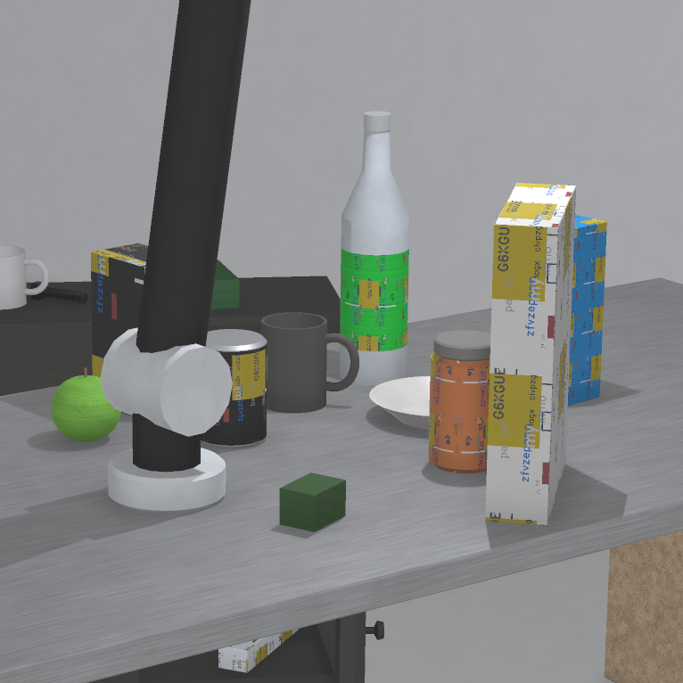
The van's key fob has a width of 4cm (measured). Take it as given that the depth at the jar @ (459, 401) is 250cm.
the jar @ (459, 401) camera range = 250cm
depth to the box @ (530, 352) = 234cm
